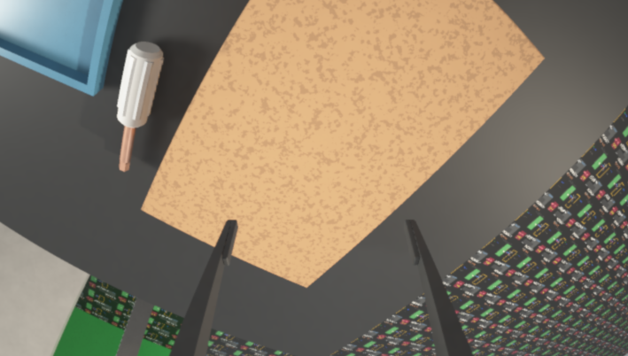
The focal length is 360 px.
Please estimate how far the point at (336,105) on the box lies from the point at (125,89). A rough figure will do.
My estimate is 15cm.
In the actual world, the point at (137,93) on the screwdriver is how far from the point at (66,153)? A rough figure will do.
Close to 13cm.
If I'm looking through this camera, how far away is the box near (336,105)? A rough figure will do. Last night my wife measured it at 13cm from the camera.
It's 13cm.
